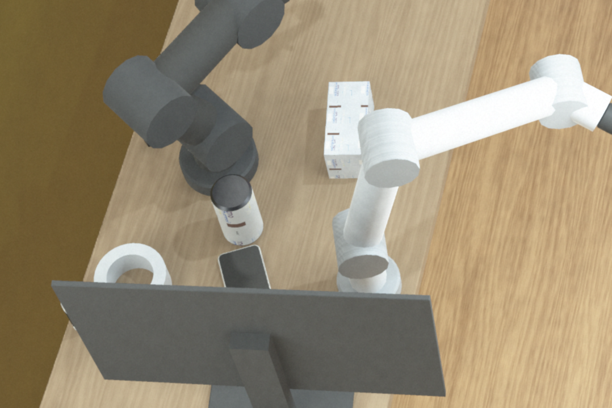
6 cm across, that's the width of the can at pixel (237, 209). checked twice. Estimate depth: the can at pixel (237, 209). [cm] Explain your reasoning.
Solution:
Actual span = 6.0 cm (from the question)
Endpoints: (217, 216), (256, 203)
Span in the image = √((256 - 217)² + (216 - 203)²) = 41 px
Focal length ≈ 1780 px
Distance from the camera = focal length · actual span / span in the image = 1780 · 6.0 / 41 = 260.5 cm
